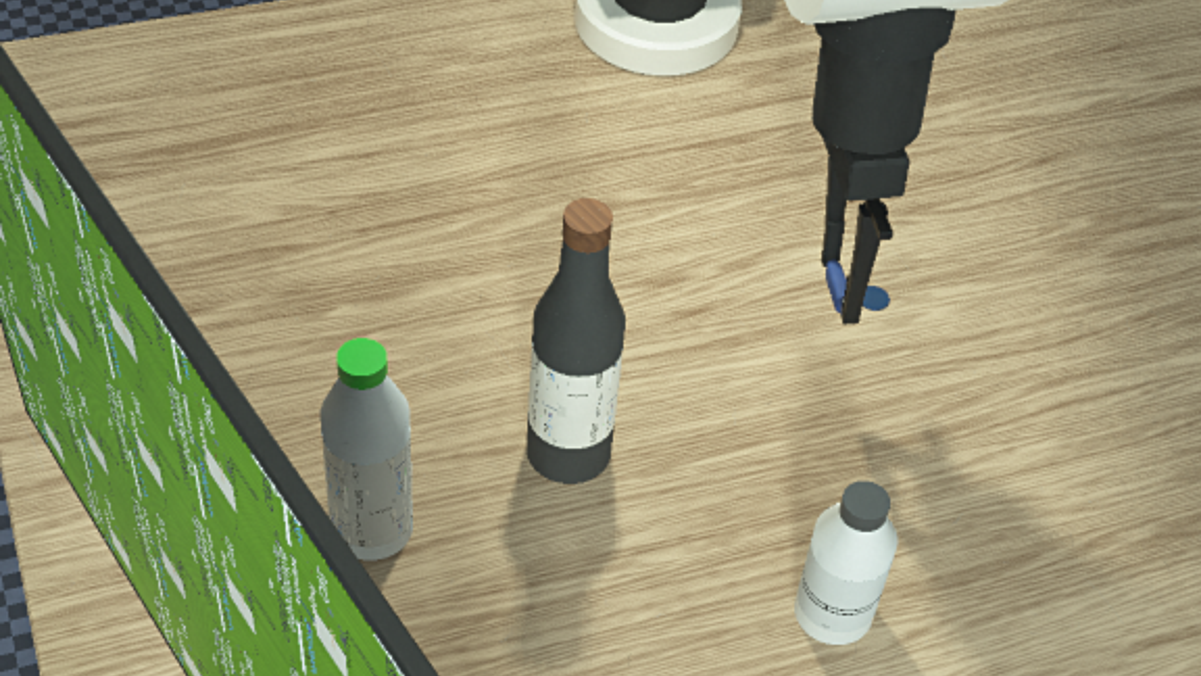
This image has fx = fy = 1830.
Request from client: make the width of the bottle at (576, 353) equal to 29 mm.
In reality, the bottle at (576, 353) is 58 mm wide.
